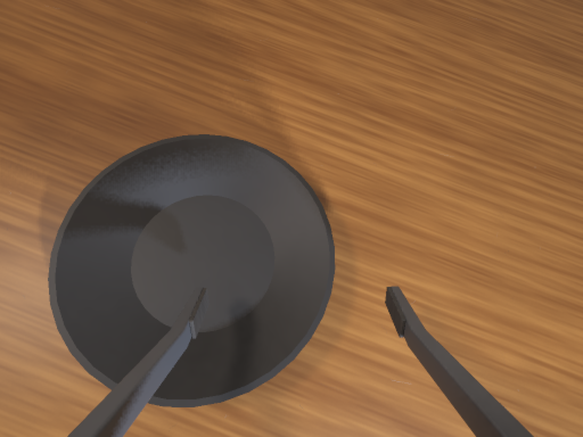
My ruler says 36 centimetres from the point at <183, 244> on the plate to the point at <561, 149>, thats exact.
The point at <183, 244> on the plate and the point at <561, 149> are 36 centimetres apart.
